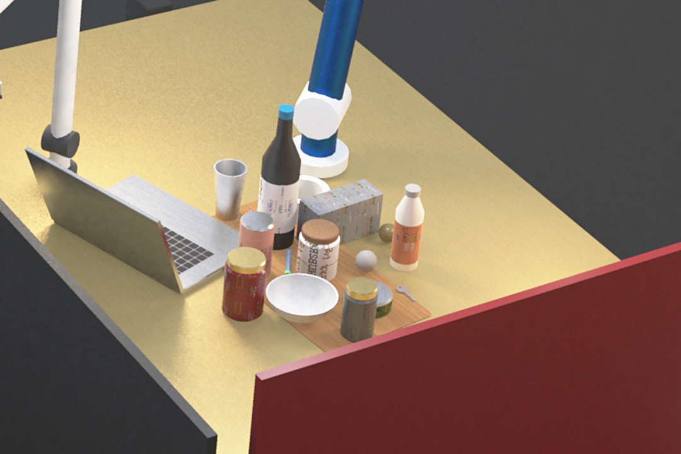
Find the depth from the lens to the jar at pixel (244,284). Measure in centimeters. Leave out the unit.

495

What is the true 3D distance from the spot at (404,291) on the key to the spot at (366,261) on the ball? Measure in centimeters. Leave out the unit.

9

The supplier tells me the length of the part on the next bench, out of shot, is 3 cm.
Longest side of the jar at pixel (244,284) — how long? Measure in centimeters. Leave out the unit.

14

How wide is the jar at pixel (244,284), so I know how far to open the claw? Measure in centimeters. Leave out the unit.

8

